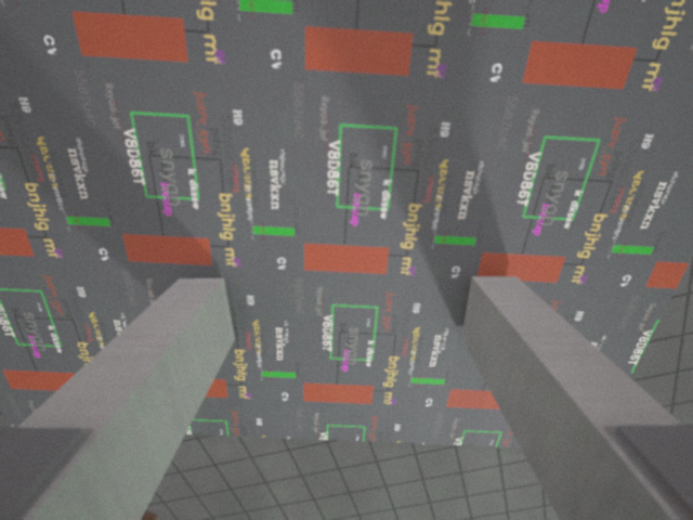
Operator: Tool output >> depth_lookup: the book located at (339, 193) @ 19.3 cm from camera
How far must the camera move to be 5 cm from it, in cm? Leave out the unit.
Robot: 14.3
